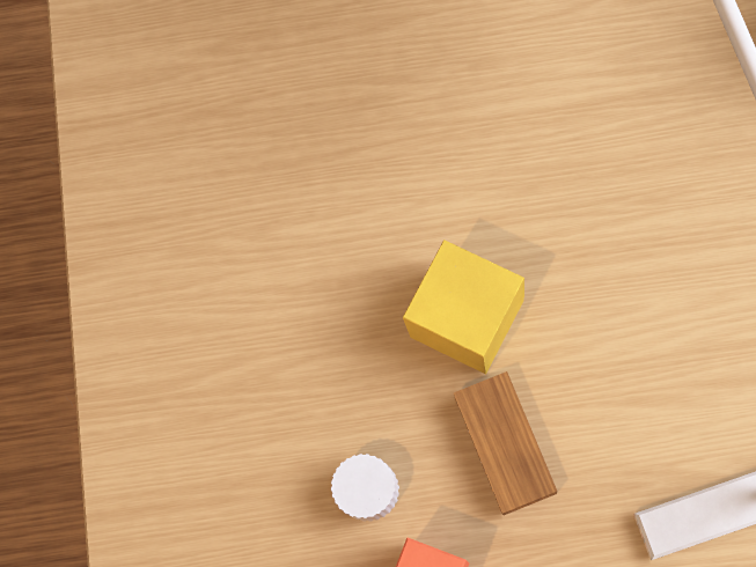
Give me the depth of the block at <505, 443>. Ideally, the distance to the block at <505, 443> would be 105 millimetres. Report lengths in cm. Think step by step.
True size ~ 8.2 cm
Edges: (480, 381), (530, 503)
Size in pixels = sqrt((530 - 480)**2 + (503 - 381)**2) = 132 px
Focal length ~ 1200 px
Depth = focal length * true size / size in pixels = 1200 * 8.2 / 132 = 74.5 cm
